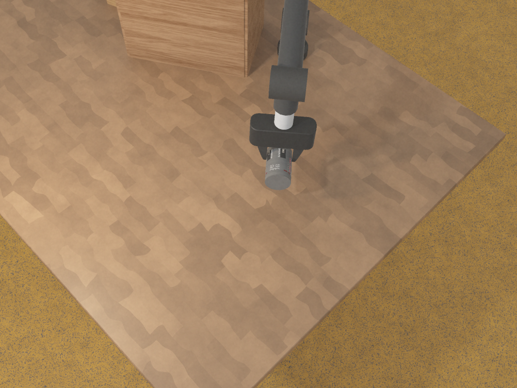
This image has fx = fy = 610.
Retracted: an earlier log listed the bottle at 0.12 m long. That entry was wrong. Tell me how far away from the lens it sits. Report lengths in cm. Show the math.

Real span ≈ 10.0 cm
Opposite edges: (277, 189), (280, 148)
Apparent span = √((280 - 277)² + (189 - 148)²) = 41 px
Distance = focal length · real span / apparent span = 610 · 10.0 / 41 = 148.8 cm
